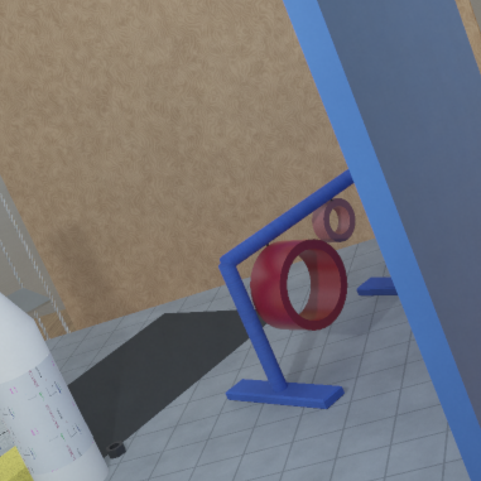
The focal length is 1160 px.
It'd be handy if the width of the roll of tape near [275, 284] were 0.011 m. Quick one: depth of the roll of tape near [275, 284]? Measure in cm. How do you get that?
True size ≈ 10.6 cm
Opposite edges: (250, 284), (346, 284)
Size in pixels = 346 - 250 = 96 px
Distance = focal length × true size / size in pixels = 1160 × 10.6 / 96 = 128.1 cm
